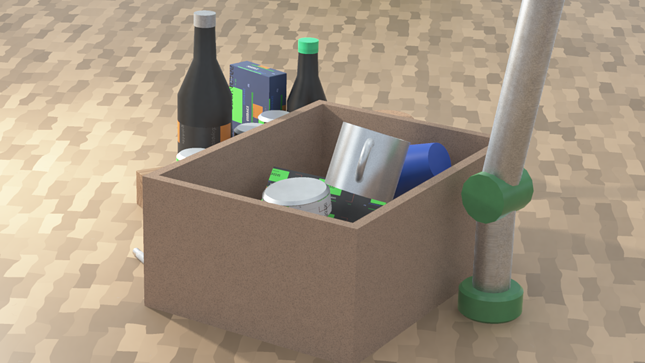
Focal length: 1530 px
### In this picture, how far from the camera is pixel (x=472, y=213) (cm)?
184 cm

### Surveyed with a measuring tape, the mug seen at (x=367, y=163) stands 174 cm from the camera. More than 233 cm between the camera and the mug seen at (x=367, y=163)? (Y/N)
N

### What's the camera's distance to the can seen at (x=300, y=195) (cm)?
174 cm

